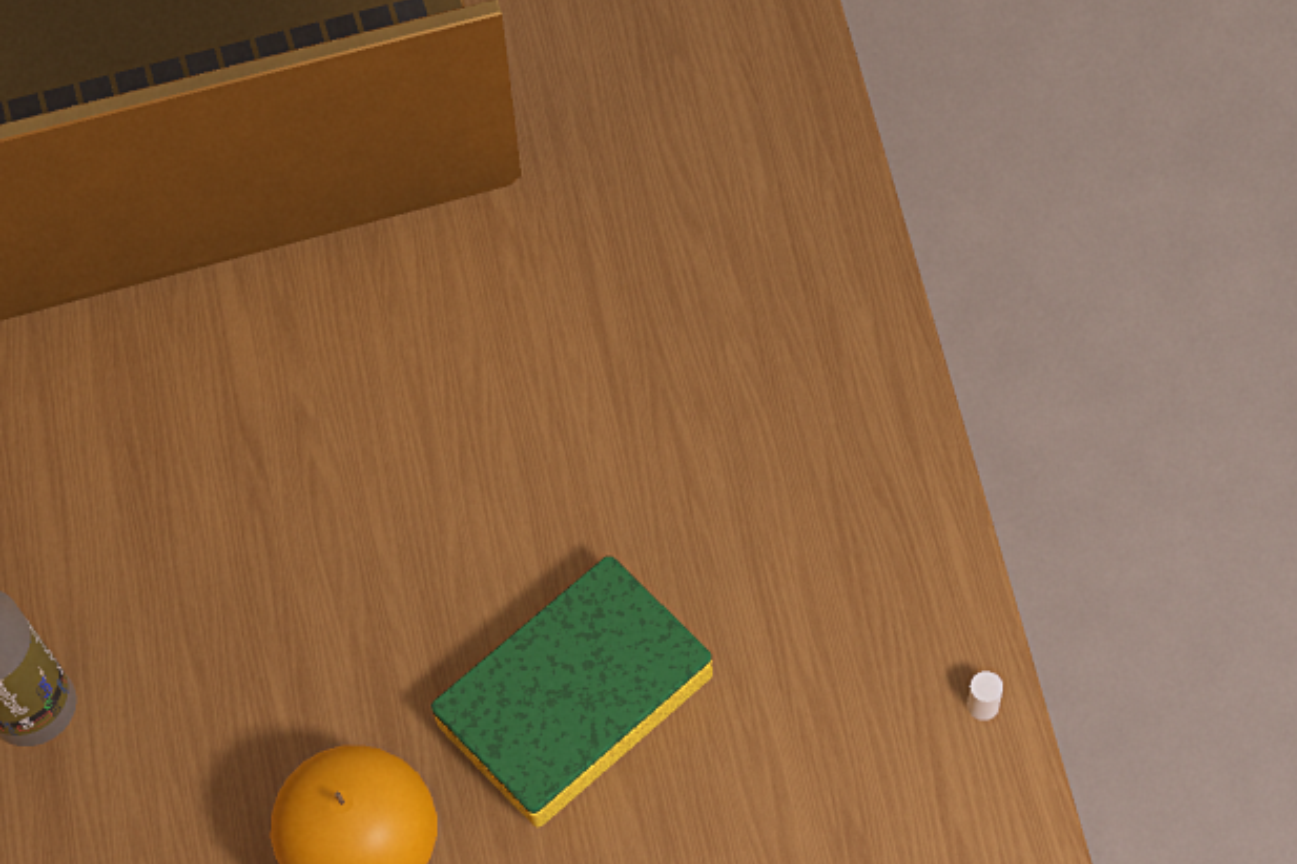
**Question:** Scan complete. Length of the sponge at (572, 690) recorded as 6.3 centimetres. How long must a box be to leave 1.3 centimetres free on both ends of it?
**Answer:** That comes to 8.9 centimetres.

